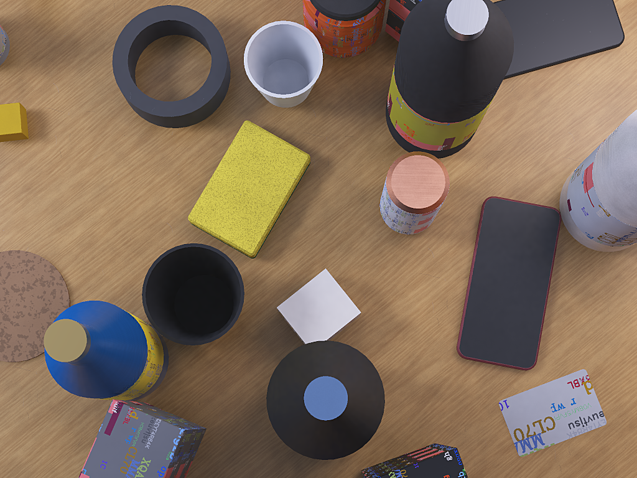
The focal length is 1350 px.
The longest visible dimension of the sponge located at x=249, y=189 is 108 millimeters.
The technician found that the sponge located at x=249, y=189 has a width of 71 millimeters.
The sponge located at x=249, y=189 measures 71 millimeters across.
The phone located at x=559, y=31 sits 1266 millimeters from the camera.
